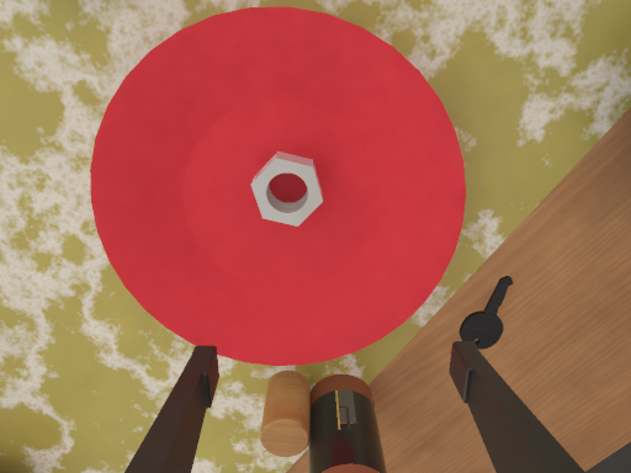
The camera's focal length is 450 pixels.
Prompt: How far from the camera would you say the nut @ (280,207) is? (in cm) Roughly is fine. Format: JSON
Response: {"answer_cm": 24}

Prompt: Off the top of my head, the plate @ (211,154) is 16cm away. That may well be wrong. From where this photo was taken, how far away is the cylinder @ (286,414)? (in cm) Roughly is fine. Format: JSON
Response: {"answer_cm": 26}

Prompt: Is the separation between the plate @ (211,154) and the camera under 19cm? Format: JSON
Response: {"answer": false}

